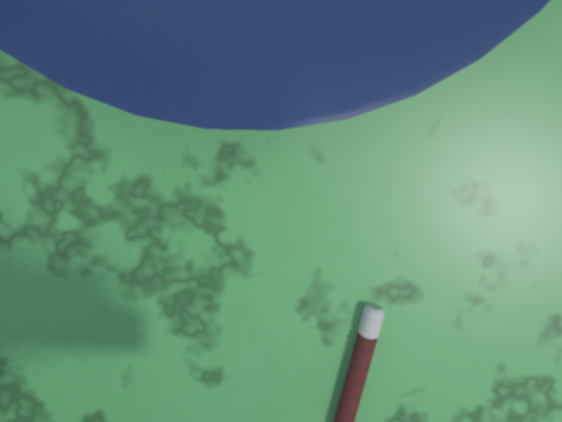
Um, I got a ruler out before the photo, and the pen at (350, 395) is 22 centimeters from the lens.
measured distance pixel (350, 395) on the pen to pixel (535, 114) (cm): 12.3
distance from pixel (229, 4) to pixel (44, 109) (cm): 7.4
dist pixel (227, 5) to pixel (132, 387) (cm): 14.5
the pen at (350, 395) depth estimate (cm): 22
